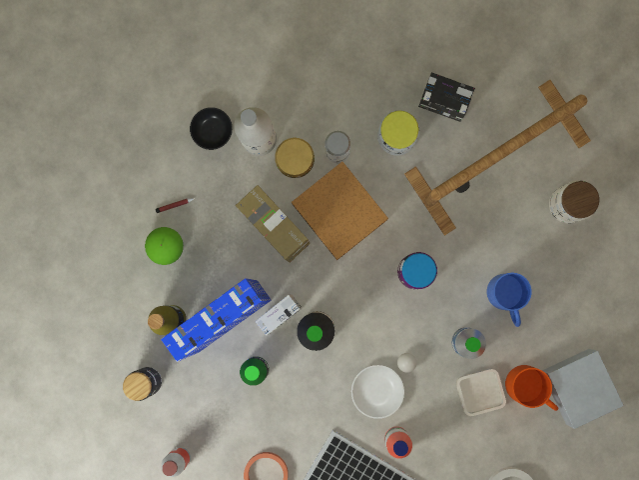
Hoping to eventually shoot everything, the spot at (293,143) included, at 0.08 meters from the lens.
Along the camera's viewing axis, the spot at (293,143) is 2.39 meters out.
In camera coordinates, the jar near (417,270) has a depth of 2.28 meters.
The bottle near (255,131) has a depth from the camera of 2.2 meters.
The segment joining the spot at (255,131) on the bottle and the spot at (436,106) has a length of 0.41 meters.
